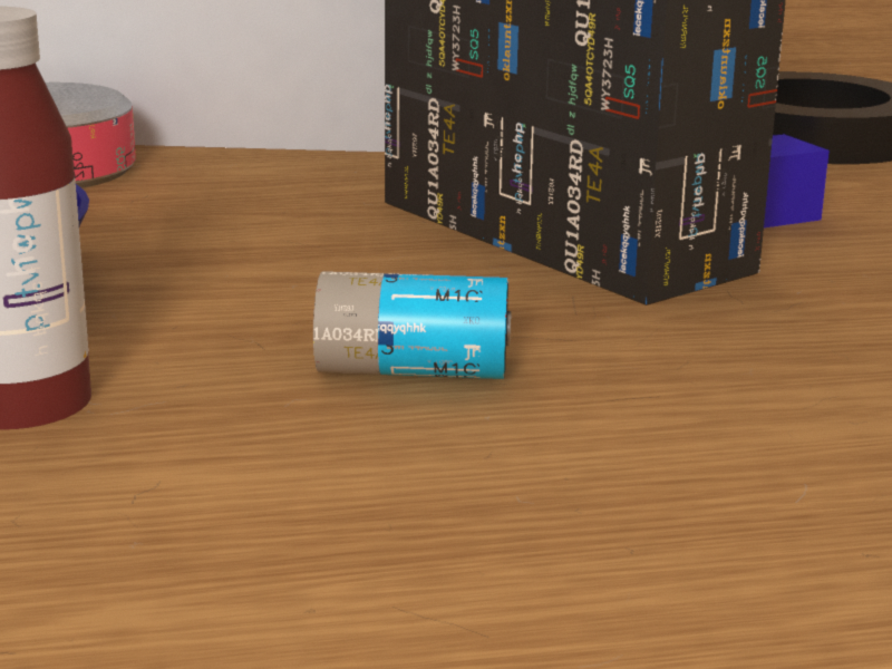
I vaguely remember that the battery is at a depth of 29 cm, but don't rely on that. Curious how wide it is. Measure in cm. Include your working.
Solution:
Depth ≈ 47.5 cm
Edge pixels: (410, 375), (414, 274)
Apparent span = √((414 − 410)² + (375 − 274)²) = 101 px
Focal length ≈ 1480 px
Actual span = depth × apparent span ÷ focal length = 47.5 × 101 ÷ 1480 = 3.2 cm
